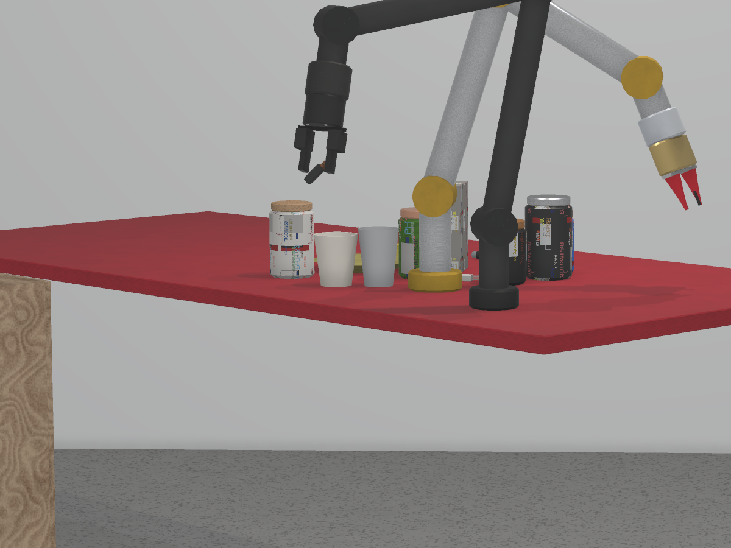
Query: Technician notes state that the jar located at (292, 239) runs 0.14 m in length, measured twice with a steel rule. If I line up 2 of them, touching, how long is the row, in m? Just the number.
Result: 0.28
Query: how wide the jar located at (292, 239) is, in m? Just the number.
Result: 0.08
